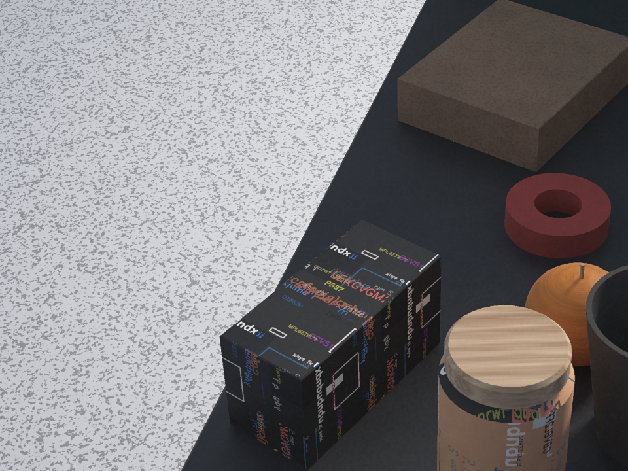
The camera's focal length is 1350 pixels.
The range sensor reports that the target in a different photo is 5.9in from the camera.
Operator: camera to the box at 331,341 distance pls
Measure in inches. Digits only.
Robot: 29.1
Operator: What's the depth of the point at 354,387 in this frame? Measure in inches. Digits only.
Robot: 30.2
